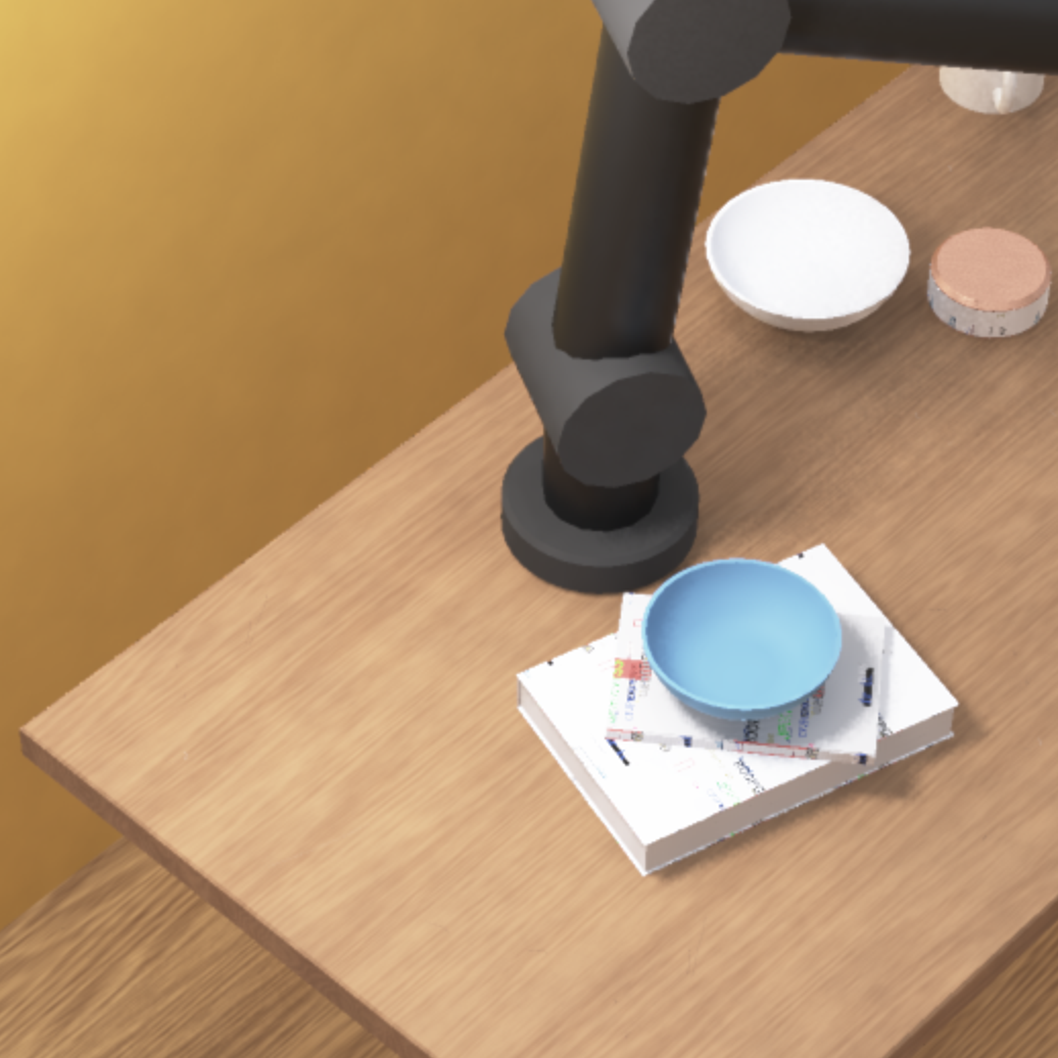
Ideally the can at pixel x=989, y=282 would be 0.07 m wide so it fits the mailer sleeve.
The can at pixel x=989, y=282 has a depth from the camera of 2.75 m.
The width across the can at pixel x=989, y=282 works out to 0.08 m.
